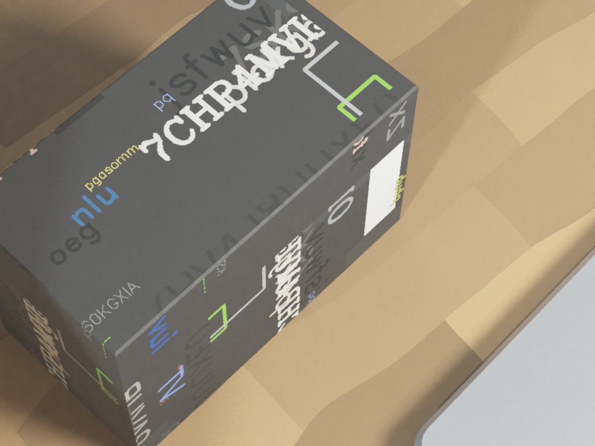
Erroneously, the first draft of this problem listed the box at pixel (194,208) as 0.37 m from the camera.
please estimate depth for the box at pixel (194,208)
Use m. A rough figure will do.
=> Roughly 0.4 m.
